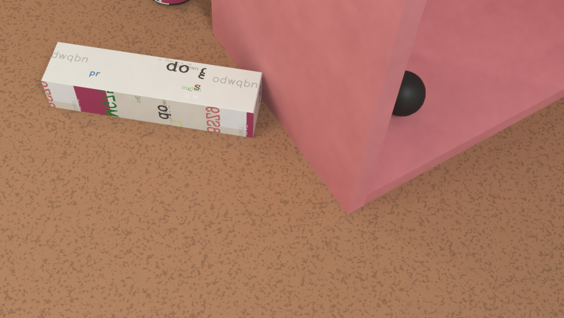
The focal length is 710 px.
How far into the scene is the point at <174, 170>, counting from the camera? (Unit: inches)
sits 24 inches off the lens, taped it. 24
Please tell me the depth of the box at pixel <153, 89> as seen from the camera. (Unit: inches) 23.9
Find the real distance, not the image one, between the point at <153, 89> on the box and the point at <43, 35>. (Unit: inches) 6.1
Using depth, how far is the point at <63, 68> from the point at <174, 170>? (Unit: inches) 5.1
